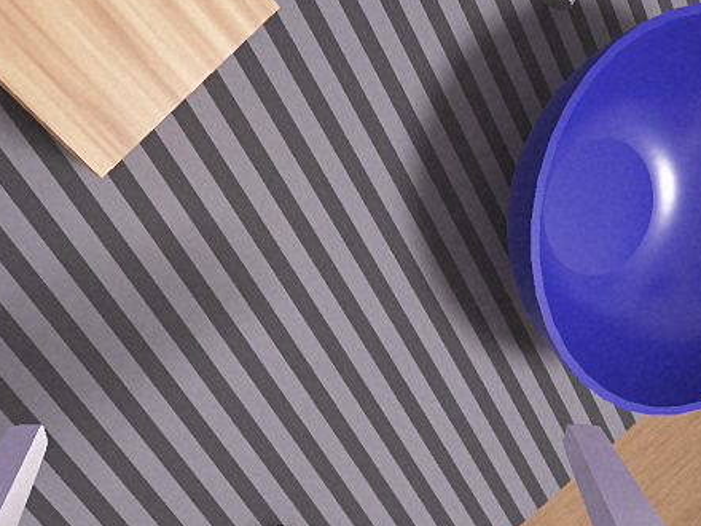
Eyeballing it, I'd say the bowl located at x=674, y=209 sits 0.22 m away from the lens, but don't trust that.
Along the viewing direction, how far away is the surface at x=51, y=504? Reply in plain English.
Relative to the camera, the surface at x=51, y=504 sits at a depth of 0.217 m.

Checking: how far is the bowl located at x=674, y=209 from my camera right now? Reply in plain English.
Measured from the camera, the bowl located at x=674, y=209 is 0.294 m away.

